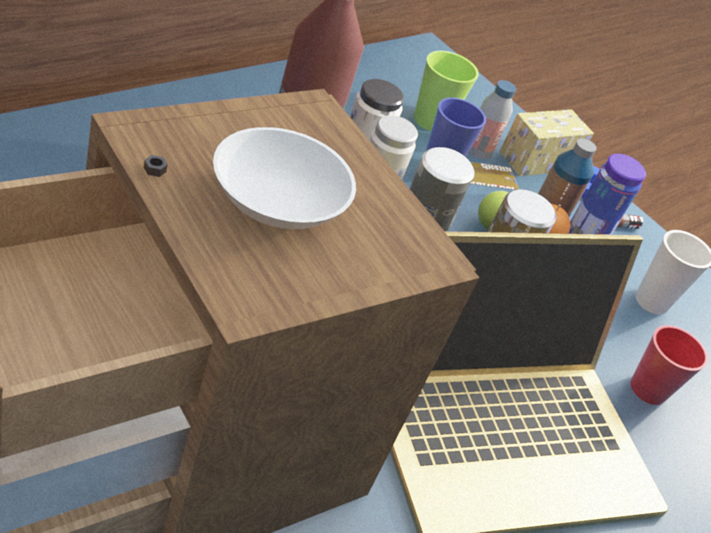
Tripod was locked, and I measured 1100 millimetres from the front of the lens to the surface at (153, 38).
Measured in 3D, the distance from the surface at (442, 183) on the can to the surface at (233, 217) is 437 millimetres.
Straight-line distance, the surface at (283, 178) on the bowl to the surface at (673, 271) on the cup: 552 millimetres.
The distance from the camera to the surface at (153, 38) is 1100 millimetres.
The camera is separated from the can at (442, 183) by 993 millimetres.
